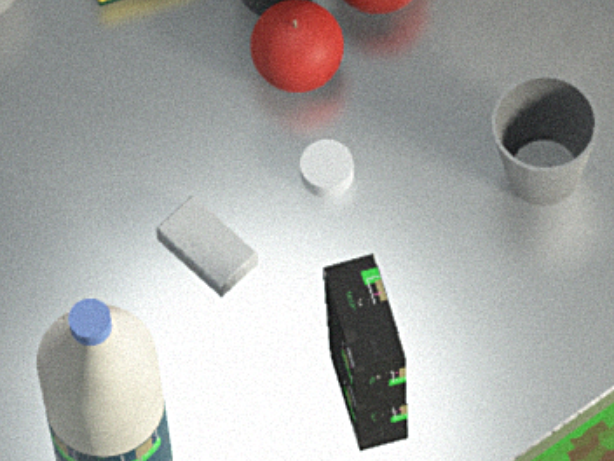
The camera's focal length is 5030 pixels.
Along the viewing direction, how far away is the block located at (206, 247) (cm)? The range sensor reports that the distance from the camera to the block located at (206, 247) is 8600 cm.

I think there's been a mix-up: it looks like 389 cm, not 8600 cm.

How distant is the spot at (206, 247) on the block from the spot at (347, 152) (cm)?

approx. 14 cm

